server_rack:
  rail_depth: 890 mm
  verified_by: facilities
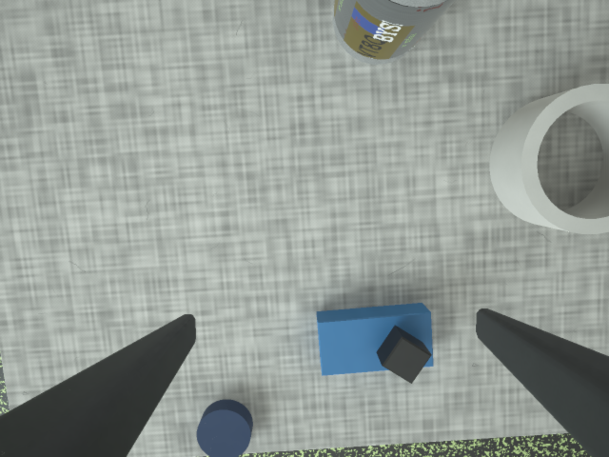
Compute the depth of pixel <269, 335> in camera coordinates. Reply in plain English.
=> Roughly 347 mm from the viewpoint.
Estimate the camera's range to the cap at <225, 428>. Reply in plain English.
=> Depth: 339 mm.
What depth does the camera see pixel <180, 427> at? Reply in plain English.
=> Approximately 356 mm.
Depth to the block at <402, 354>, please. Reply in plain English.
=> Roughly 297 mm from the viewpoint.
